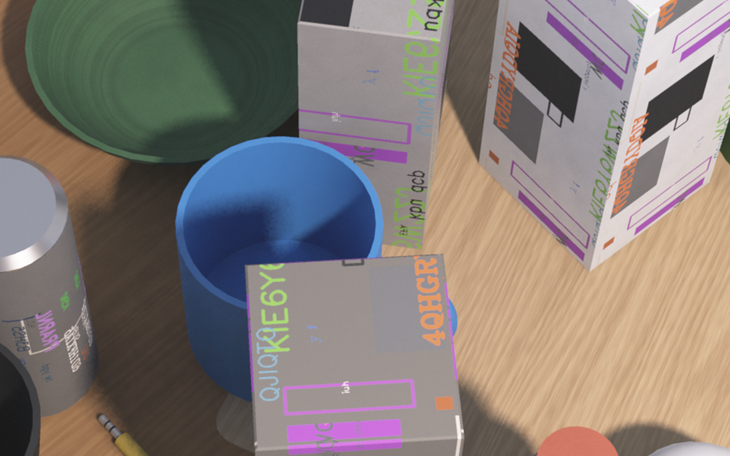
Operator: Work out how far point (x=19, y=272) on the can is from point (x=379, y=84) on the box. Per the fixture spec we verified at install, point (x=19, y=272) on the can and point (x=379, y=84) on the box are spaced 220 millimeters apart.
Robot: Using the given value, 220 millimeters.
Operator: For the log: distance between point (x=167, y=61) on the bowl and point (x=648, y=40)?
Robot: Straight line: 384 millimeters.
